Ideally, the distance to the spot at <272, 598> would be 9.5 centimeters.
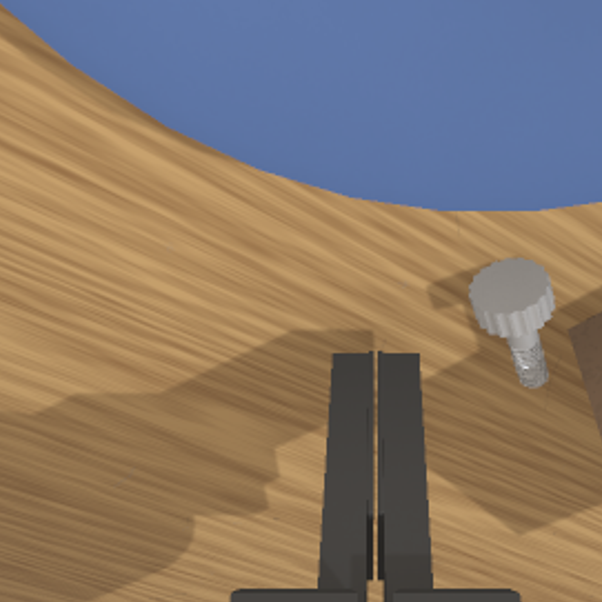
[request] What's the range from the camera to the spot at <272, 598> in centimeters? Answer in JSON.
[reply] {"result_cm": 9.4}
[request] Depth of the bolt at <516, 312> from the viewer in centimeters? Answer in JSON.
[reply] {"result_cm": 11.3}
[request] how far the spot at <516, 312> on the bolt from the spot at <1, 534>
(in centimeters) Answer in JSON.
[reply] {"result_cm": 15.8}
